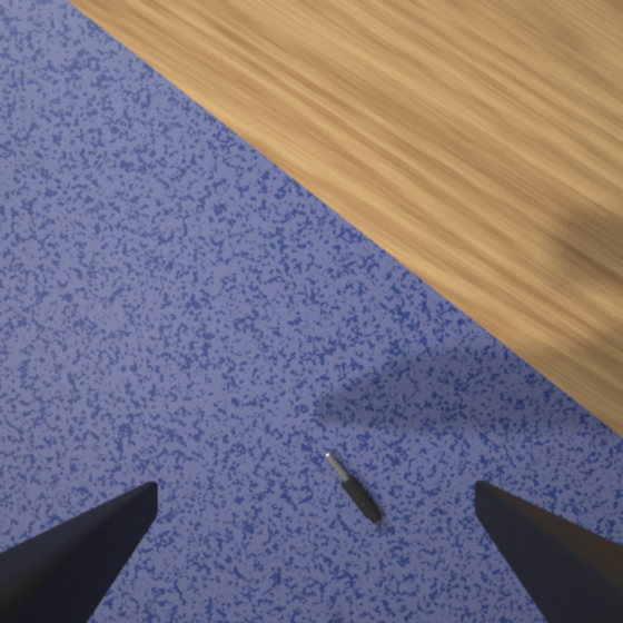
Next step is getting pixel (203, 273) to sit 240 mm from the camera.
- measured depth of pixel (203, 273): 215 mm
